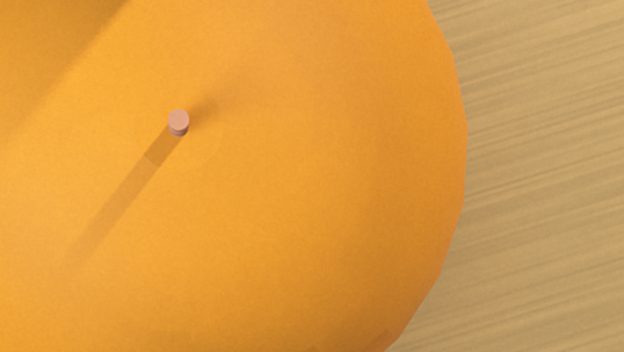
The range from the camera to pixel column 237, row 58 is 40.7 centimetres.
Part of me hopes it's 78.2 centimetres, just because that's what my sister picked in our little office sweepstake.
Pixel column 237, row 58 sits 40.7 centimetres from the camera.
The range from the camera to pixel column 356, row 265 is 41.5 centimetres.
